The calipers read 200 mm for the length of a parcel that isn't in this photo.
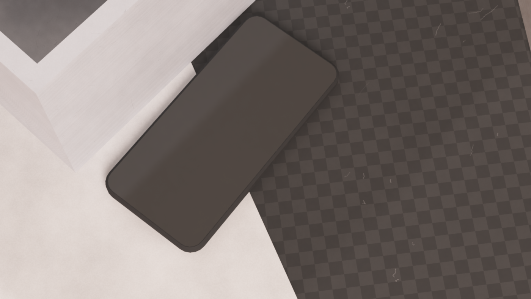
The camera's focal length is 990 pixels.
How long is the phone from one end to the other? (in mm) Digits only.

158

